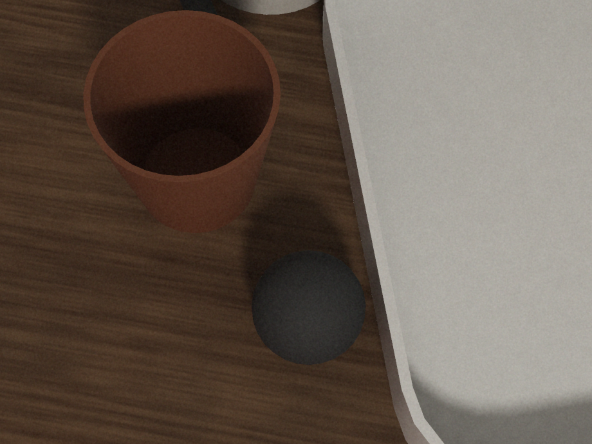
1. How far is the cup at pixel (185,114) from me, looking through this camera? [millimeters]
538 mm
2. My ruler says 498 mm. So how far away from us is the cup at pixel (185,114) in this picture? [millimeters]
498 mm
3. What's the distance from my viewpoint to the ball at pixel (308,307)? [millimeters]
428 mm
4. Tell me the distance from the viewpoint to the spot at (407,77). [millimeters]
521 mm
